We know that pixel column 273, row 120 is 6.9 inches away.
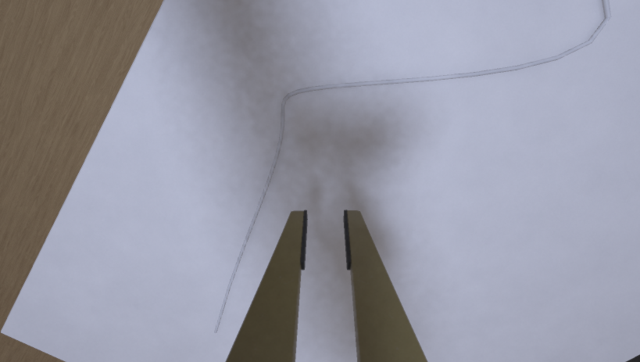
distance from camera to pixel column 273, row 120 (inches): 6.9
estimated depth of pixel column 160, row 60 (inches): 6.5
